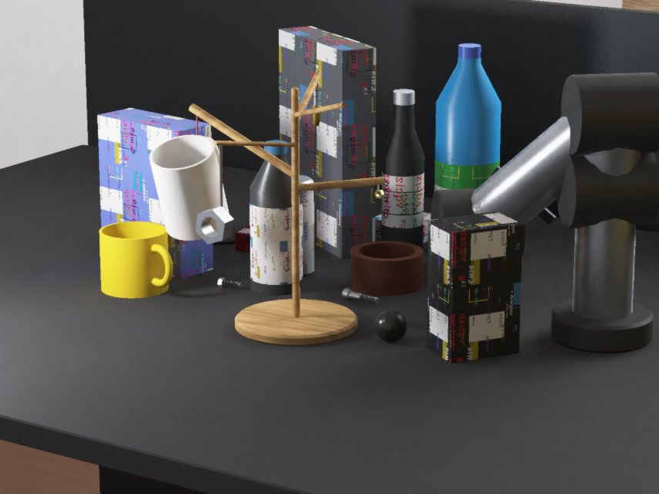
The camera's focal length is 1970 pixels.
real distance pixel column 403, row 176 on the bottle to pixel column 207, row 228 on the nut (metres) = 0.48
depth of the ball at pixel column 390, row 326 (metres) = 2.4
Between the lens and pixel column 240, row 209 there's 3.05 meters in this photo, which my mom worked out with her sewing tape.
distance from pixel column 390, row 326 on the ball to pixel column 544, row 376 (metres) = 0.21
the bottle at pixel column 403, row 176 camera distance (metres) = 2.77
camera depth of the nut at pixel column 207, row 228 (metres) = 2.37
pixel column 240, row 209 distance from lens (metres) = 3.05
